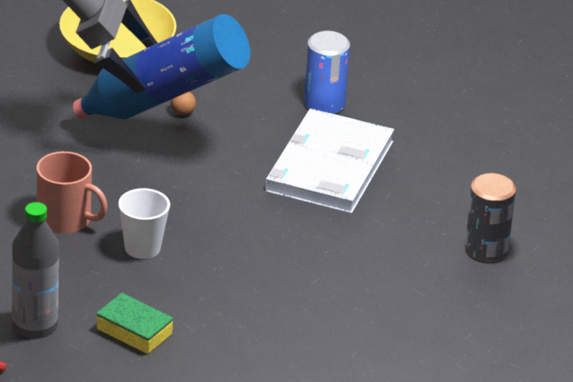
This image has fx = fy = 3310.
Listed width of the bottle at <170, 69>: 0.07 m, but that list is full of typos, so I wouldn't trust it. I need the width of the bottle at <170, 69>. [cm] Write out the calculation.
Distance ≈ 505.6 cm
Edges: (148, 47), (171, 98)
Apparent size = sqrt((171 - 148)^2 + (98 - 47)^2) = 56 px
Real size = distance * apparent size / focal length = 505.6 * 56 / 3310 = 8.6 cm
